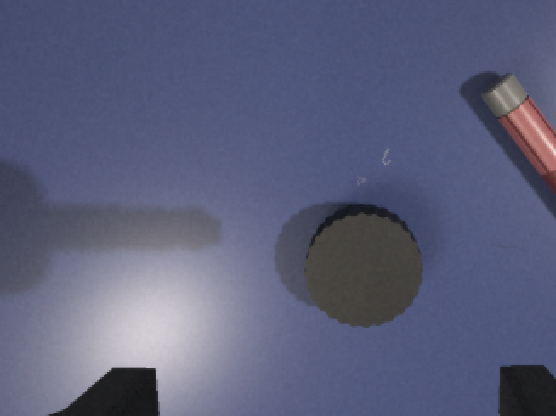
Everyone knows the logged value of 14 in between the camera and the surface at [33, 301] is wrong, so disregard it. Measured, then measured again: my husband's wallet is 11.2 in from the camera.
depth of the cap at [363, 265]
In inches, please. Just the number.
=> 9.3
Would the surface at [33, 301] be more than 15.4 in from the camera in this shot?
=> Nope
